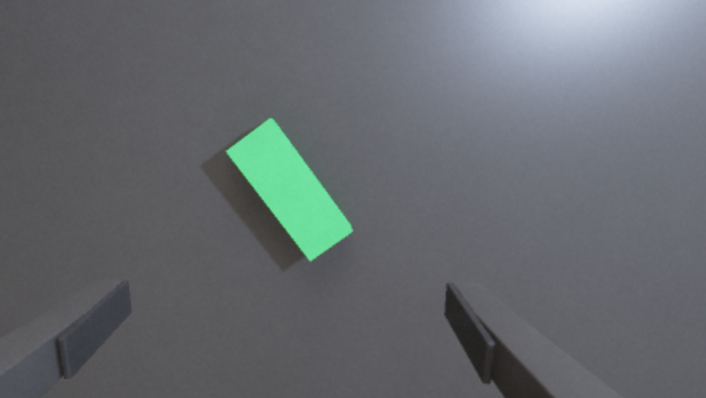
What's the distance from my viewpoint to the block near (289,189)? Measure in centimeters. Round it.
The depth is 23 cm.
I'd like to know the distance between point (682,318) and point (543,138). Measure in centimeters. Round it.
Estimated: 15 cm.
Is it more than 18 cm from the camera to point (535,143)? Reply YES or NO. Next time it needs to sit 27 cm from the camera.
YES
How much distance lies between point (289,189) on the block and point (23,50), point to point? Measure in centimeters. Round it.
It's about 16 cm.
